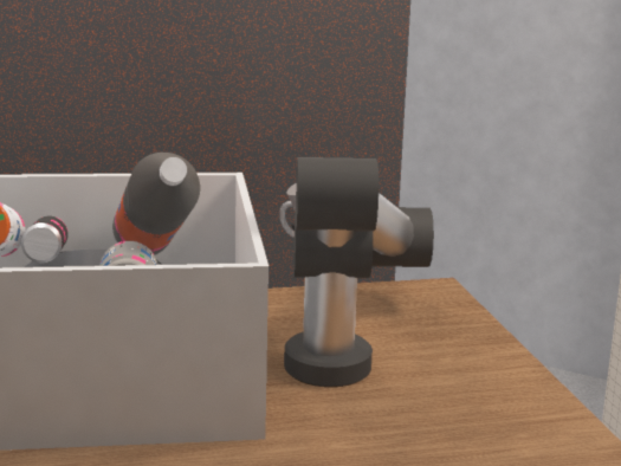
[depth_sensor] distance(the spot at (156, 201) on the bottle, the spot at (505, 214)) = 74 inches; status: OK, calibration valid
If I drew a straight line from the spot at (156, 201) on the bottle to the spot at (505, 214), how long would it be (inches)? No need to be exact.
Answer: 74 inches
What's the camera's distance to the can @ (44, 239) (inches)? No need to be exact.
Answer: Roughly 42 inches
